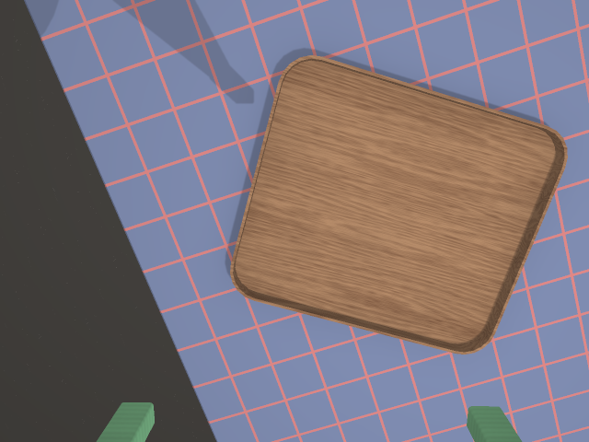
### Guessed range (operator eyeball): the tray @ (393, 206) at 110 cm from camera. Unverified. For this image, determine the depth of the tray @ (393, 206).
40 cm or so.

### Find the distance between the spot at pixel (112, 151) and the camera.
Approximately 39.7 cm.

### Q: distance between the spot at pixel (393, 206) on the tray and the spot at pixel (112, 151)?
24.9 cm or so.

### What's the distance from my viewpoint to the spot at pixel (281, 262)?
Somewhere near 41.4 cm.

